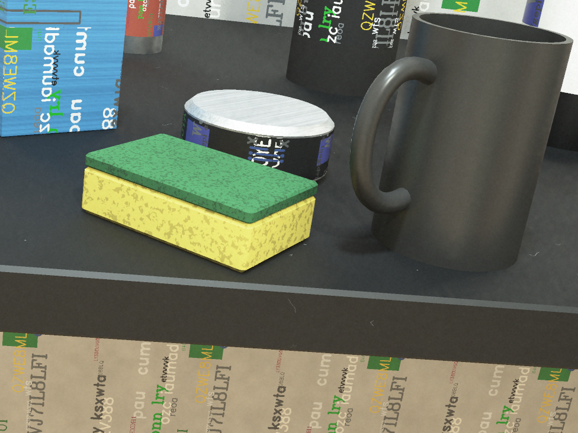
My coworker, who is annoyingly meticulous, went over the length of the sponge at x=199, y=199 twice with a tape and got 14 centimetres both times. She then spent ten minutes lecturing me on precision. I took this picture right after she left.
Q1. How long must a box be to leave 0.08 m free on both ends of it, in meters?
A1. 0.3

